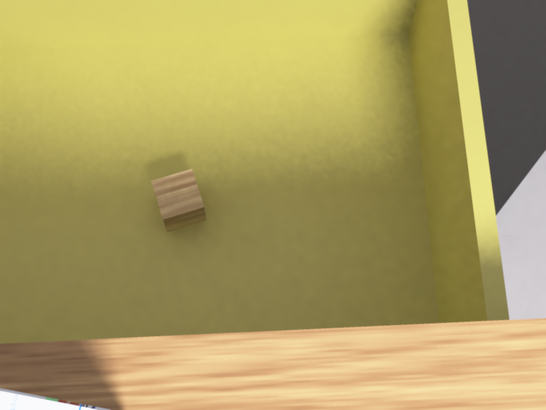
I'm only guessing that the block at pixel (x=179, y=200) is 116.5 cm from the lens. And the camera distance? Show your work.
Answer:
Physical size: about 1.9 cm
Opposite edges: (158, 206), (199, 194)
Apparent size = sqrt((199 - 158)^2 + (206 - 194)^2) = 43 px
Focal length: about 930 px
Depth = focal length * physical size / apparent size = 930 * 1.9 / 43 = 41.1 cm
